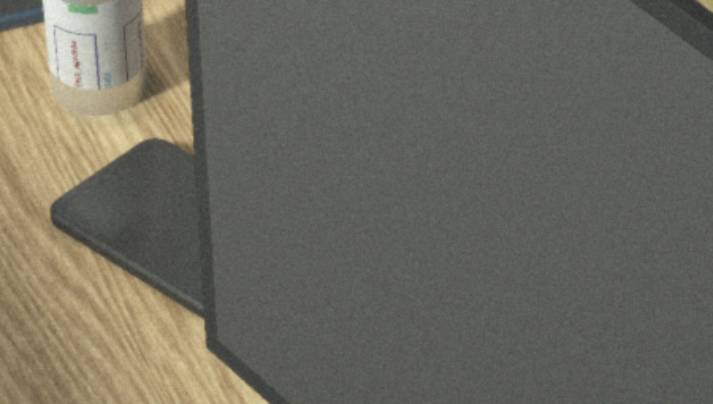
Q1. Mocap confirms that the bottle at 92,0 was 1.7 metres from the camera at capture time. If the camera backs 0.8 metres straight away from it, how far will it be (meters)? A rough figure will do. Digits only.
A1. 2.5

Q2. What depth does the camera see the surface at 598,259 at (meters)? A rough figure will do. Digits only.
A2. 1.3

